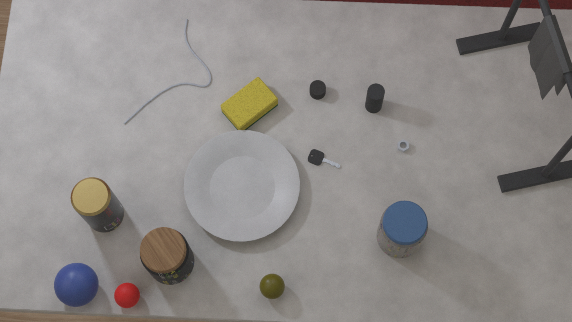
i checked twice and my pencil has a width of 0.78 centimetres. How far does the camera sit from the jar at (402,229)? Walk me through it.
Real size ≈ 7.6 cm
Endpoints: (380, 218), (423, 240)
Size in the image = √((423 − 380)² + (240 − 218)²) = 48 px
Focal length ≈ 900 px
Depth = focal length × real size ÷ size in the image = 900 × 7.6 ÷ 48 = 142.5 cm
